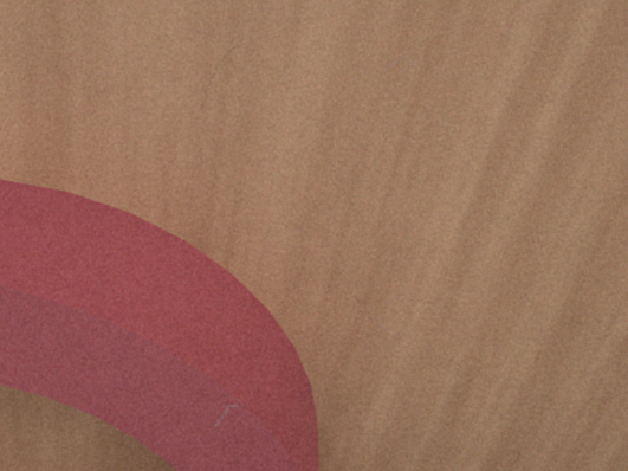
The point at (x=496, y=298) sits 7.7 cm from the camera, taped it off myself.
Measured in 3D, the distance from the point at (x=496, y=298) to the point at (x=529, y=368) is 1.4 cm.
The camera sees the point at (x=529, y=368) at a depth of 8.3 cm.
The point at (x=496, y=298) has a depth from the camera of 7.7 cm.
